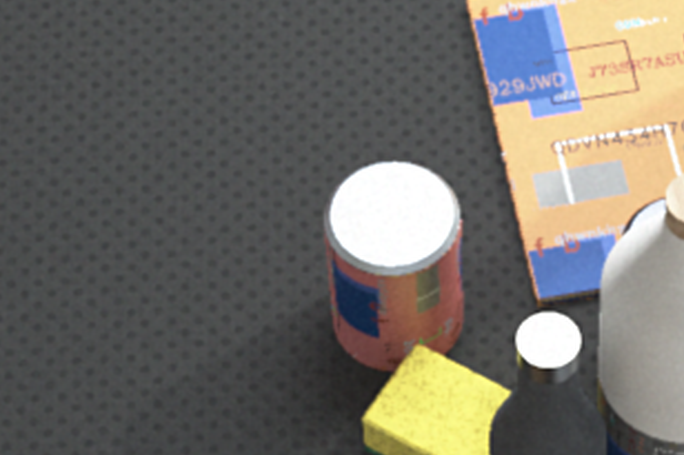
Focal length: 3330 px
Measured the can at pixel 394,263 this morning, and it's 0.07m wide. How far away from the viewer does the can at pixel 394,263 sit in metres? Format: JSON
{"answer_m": 1.76}

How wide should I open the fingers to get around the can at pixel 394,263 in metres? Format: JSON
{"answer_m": 0.07}

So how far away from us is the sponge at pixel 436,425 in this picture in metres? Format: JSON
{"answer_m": 1.79}

